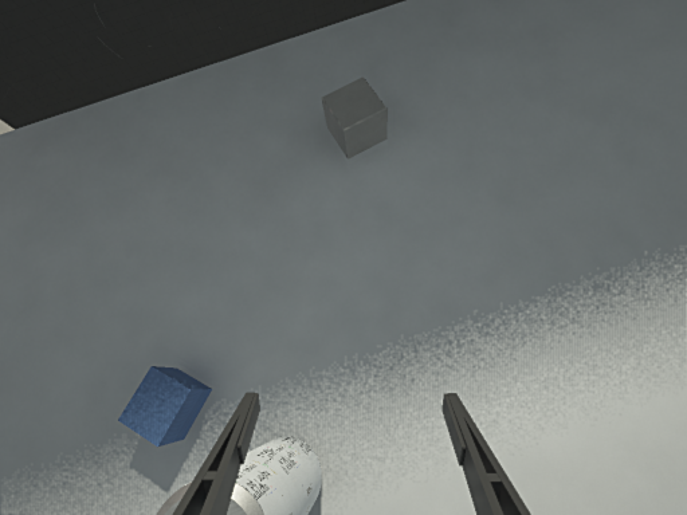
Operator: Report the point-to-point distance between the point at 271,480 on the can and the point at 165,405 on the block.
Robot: 124 mm.
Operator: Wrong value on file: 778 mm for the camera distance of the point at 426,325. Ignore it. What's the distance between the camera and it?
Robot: 291 mm.
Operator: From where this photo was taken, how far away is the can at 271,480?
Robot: 172 mm.
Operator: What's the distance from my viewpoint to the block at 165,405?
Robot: 255 mm.
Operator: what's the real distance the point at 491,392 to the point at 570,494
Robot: 78 mm.
